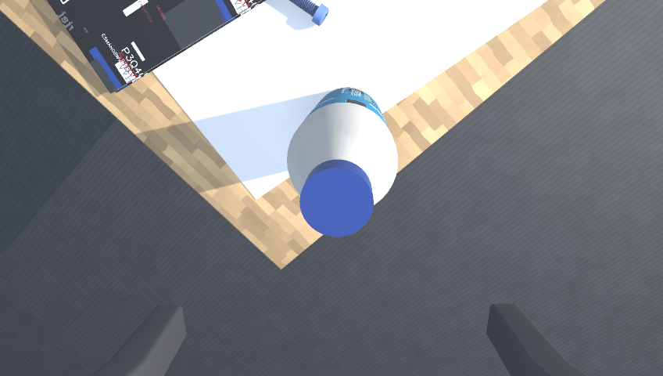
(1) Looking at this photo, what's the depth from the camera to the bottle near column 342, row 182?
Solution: Roughly 0.146 m from the viewpoint.
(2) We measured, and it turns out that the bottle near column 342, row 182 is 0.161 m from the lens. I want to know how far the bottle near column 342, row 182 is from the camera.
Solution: That's 0.161 m.
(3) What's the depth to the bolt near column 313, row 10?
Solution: It's 0.328 m away.
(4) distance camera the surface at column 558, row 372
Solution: Depth: 0.09 m.
